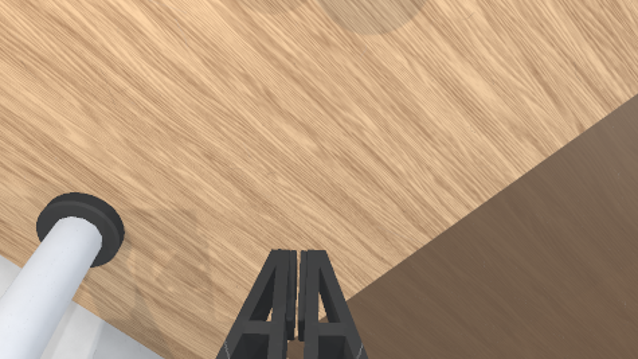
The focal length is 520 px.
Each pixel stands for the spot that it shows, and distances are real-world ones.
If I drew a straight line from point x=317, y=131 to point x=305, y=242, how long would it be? around 0.139 metres
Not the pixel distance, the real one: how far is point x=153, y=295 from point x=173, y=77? around 0.281 metres
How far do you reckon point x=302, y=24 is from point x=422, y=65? around 0.117 metres
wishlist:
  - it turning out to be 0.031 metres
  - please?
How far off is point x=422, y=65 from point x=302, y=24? around 0.117 metres
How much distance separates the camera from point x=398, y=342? around 1.576 metres
